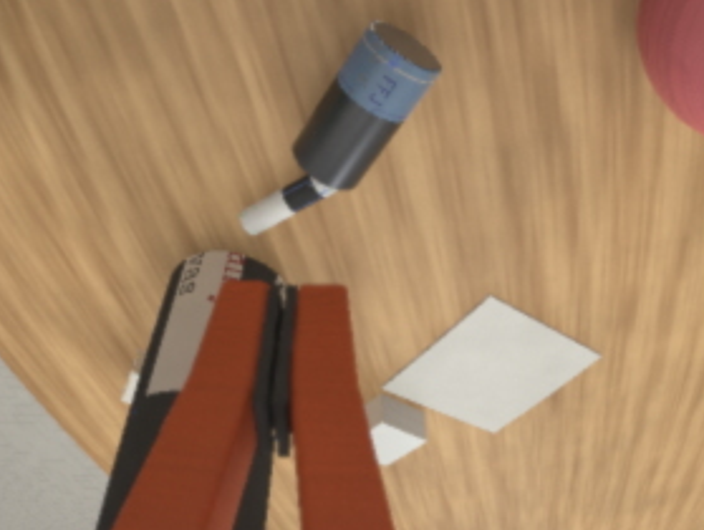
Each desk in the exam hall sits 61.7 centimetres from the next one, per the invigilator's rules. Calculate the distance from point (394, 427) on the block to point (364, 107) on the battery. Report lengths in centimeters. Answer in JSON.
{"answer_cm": 18}

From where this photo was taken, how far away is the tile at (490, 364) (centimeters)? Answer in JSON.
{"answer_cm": 29.6}

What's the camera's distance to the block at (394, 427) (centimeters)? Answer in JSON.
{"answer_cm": 30.5}

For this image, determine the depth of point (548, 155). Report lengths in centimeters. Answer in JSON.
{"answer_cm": 21.9}

